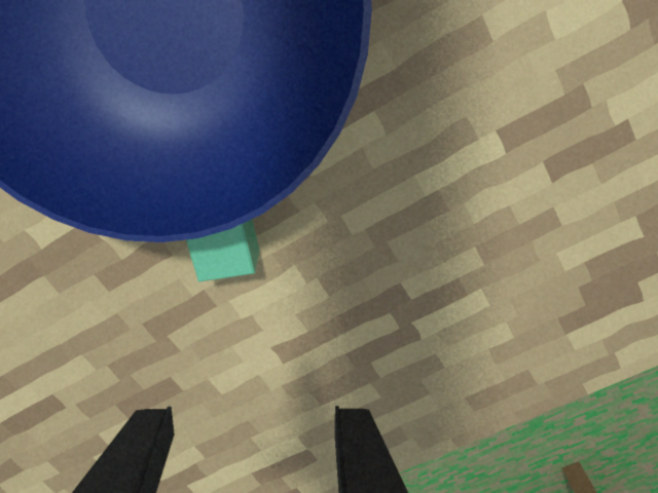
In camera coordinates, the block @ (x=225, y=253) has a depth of 27.7 cm.
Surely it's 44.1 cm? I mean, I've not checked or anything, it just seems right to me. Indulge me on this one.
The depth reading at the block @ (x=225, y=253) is 27.7 cm.
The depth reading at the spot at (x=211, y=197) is 25.4 cm.
